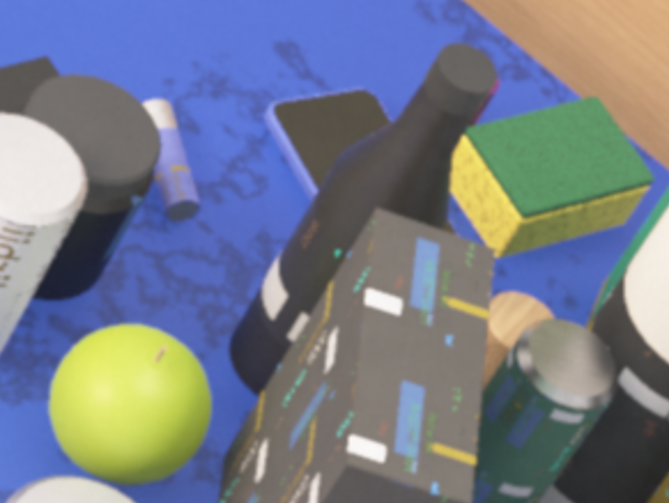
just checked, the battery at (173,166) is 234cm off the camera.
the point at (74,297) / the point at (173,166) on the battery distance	10cm.
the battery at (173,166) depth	234cm.
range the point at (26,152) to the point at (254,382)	18cm.
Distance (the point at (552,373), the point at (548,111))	27cm.
